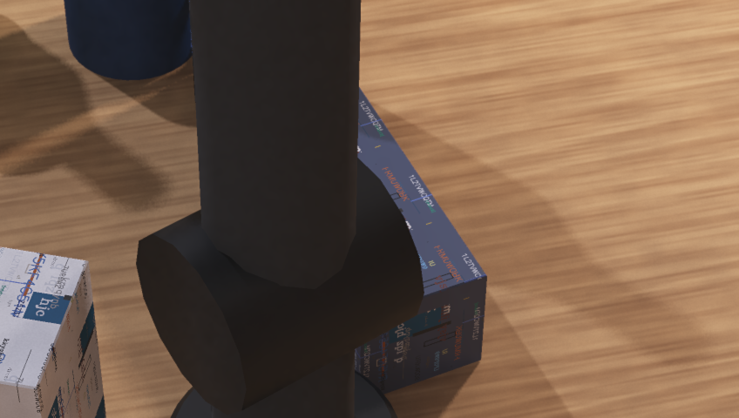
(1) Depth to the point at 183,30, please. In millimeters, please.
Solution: 1360mm
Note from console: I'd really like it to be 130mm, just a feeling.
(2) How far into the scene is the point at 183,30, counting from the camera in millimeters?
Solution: 1360mm
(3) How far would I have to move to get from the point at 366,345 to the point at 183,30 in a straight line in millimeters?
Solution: 288mm
